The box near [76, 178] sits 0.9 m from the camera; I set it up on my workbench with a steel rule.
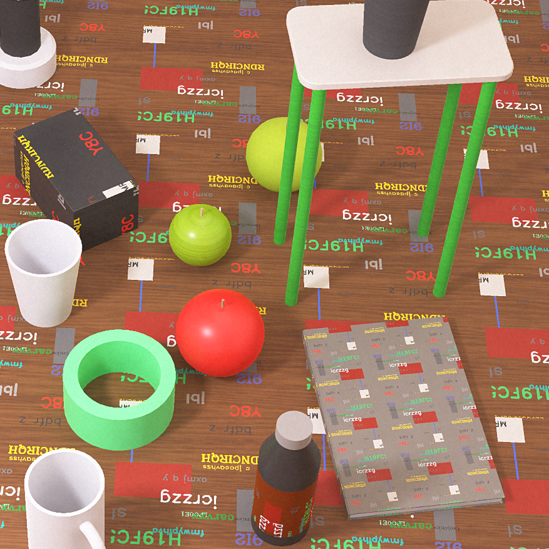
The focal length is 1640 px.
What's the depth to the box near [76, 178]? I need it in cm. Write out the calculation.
Depth ~ 90.0 cm (from the question)
So the depth is 90.0 cm.
